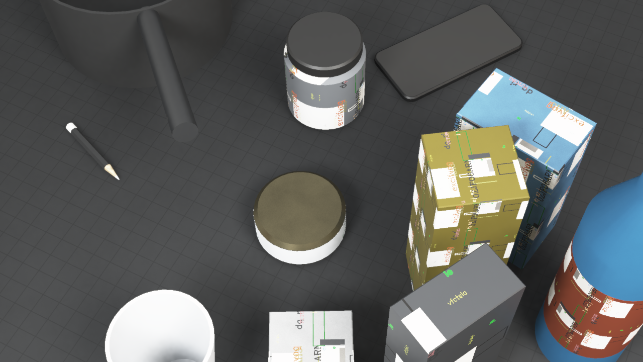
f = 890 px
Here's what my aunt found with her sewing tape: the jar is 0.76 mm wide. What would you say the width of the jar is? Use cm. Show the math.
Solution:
0.76 mm can't be right, so I'll go by the picture.
Distance ~ 84.8 cm
Edge pixels: (285, 70), (364, 70)
Size in the image = 364 - 285 = 79 px
Real size = distance * size in the image / focal length = 84.8 * 79 / 890 = 7.5 cm
